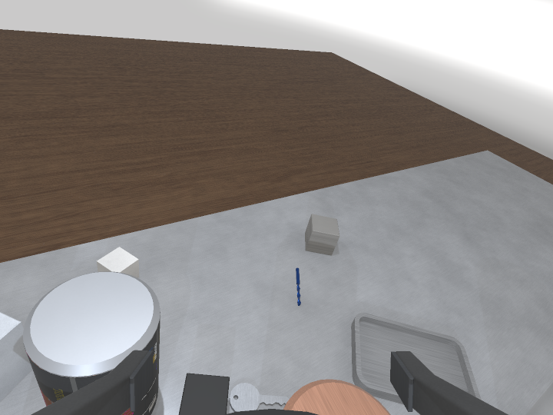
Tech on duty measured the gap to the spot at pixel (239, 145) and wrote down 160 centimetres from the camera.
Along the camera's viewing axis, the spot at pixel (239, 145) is 160 centimetres out.
